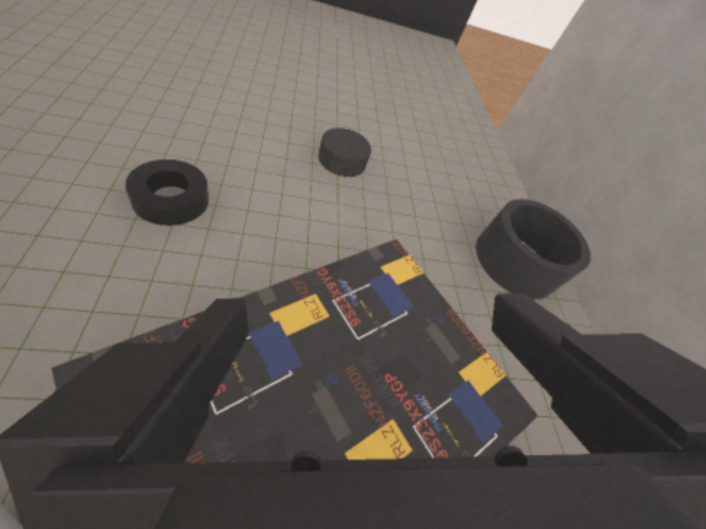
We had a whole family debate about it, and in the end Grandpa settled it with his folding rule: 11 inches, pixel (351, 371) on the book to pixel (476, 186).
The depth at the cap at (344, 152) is 12.8 inches.
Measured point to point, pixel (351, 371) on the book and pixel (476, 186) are 11 inches apart.
